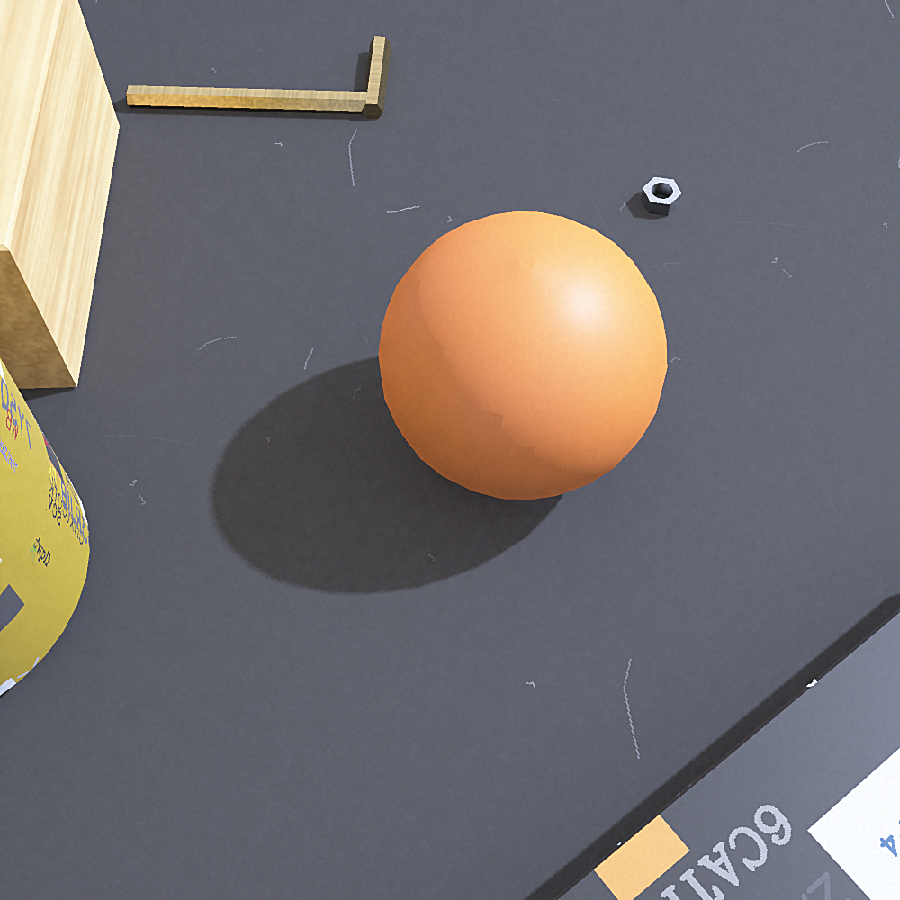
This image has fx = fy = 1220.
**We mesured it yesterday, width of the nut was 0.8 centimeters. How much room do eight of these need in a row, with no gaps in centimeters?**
6.4 centimetres

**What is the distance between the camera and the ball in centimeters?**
18.5 centimetres

